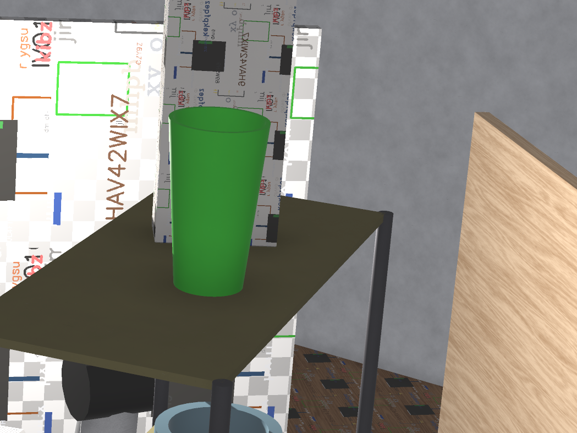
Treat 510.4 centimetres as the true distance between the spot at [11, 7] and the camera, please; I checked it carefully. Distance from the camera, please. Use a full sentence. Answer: The depth of the spot at [11, 7] is 510.4 centimetres.
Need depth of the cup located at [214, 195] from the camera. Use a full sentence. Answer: Relative to the camera, the cup located at [214, 195] sits at a depth of 113.1 centimetres.
